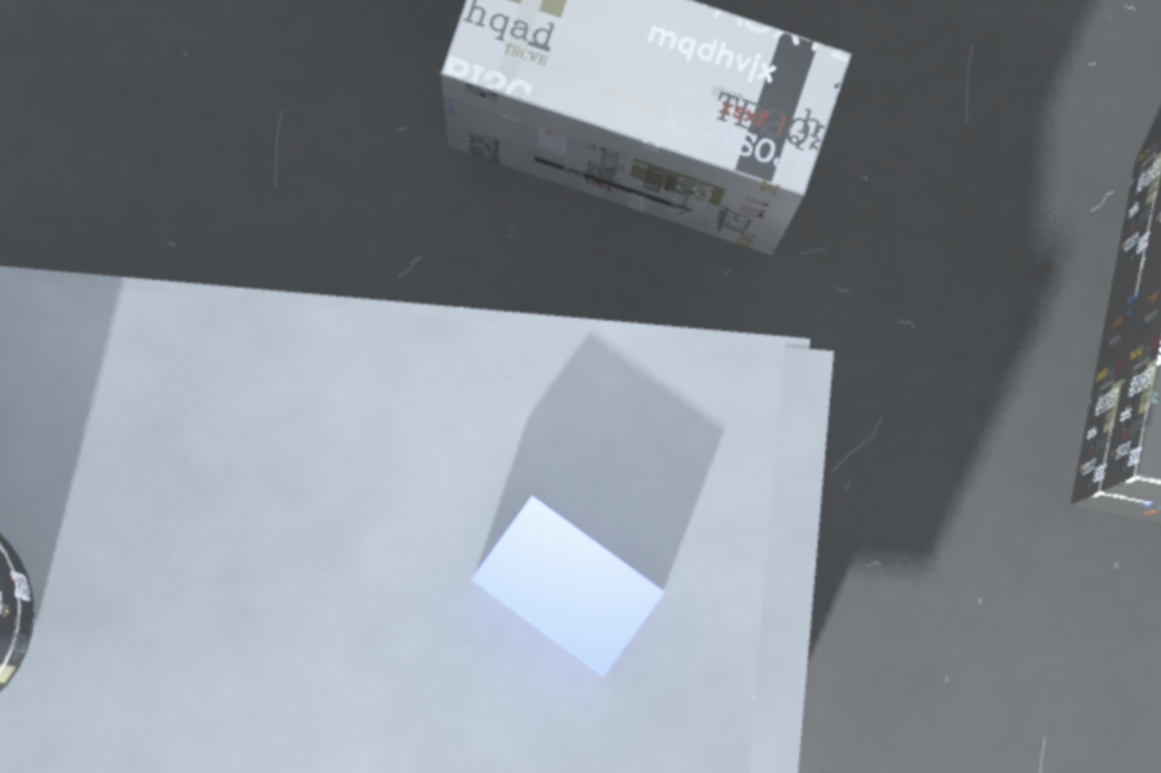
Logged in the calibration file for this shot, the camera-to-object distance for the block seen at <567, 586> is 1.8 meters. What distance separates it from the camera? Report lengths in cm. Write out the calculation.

Depth ≈ 180.0 cm (given)
So the depth is 180.0 cm.
